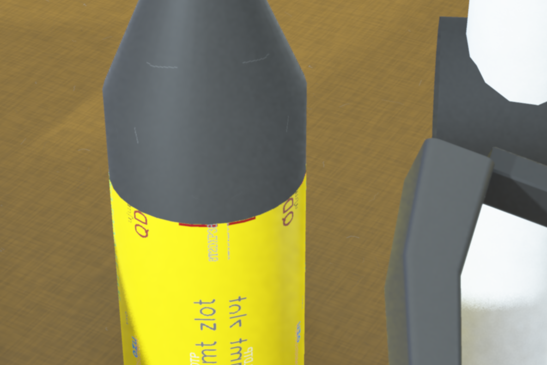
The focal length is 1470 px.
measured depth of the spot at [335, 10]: 99.5 centimeters
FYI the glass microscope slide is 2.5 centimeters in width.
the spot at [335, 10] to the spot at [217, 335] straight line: 46.7 centimeters
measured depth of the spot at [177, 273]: 55.1 centimeters
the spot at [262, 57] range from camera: 52 centimeters
